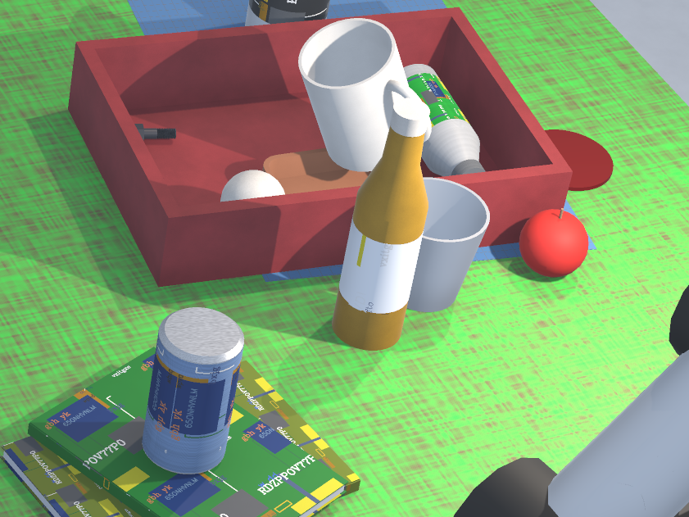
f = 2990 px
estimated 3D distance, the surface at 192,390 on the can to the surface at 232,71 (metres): 0.55
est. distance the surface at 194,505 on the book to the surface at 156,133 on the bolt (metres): 0.5
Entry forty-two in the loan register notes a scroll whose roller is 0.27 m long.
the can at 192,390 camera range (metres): 2.27
